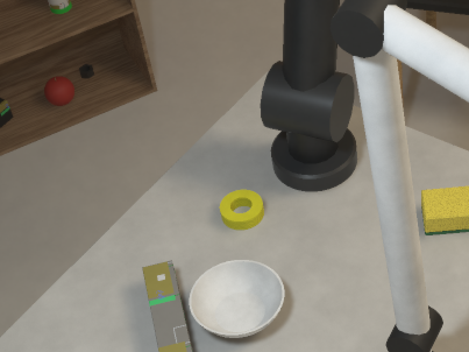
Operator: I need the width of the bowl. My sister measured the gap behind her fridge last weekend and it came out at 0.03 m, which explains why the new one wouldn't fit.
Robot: 0.12 m
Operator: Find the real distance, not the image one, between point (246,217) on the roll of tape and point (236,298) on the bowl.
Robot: 0.14 m
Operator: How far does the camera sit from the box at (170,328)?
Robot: 1.55 m
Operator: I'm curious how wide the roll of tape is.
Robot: 0.06 m
